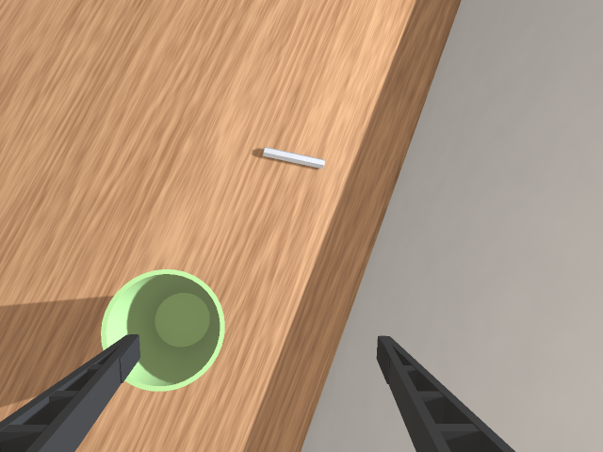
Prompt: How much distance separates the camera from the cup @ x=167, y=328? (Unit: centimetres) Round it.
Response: 36cm

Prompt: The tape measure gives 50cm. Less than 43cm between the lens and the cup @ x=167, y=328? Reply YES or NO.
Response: NO

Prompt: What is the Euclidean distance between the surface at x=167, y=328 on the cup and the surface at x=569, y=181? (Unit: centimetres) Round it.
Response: 60cm

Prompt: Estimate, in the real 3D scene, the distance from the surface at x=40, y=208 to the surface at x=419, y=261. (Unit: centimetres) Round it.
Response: 83cm

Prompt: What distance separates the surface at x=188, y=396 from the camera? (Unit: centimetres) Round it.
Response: 50cm

